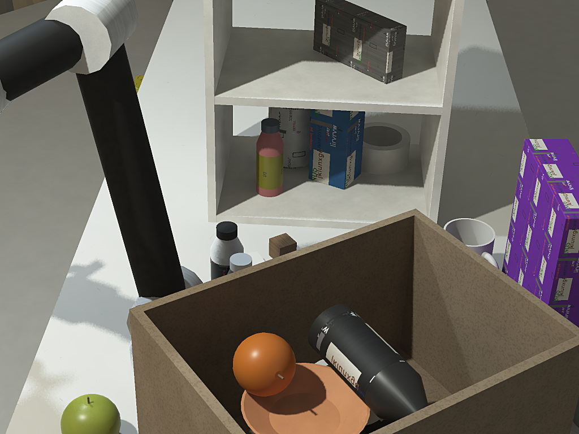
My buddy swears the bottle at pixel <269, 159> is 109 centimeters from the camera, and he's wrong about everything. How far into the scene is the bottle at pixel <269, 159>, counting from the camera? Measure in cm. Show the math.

Physical span ≈ 4.4 cm
Opposite edges: (256, 157), (282, 157)
Apparent span = 282 - 256 = 26 px
Focal length ≈ 1020 px
Depth = focal length · physical span / apparent span = 1020 · 4.4 / 26 = 172.6 cm
